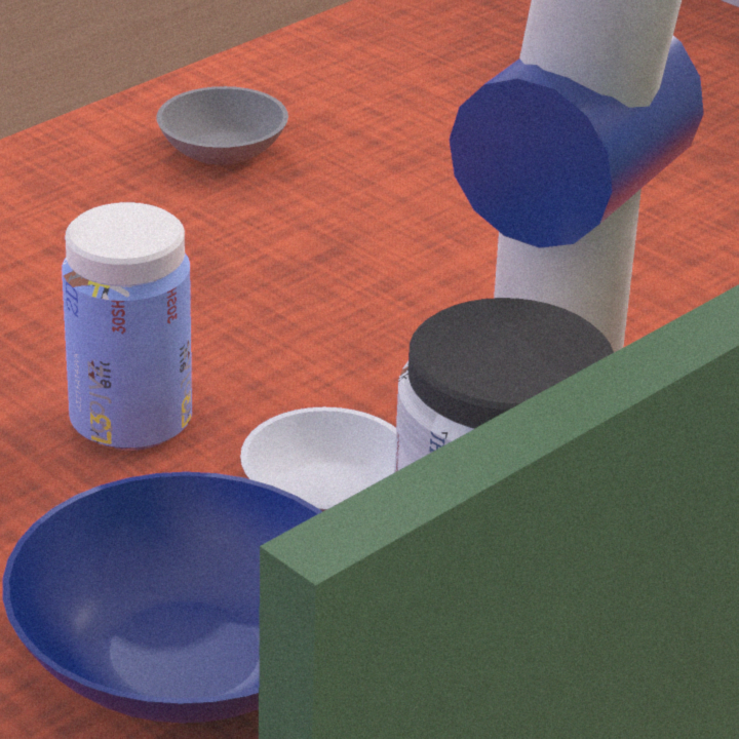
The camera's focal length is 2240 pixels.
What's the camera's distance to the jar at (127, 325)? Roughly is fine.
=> 104 centimeters
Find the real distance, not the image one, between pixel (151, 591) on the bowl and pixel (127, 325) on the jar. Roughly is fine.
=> 13 centimeters
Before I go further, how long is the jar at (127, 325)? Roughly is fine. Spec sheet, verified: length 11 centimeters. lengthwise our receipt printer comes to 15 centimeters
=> 11 centimeters
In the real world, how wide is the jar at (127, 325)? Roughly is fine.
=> 5 centimeters
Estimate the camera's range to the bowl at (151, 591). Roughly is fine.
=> 92 centimeters
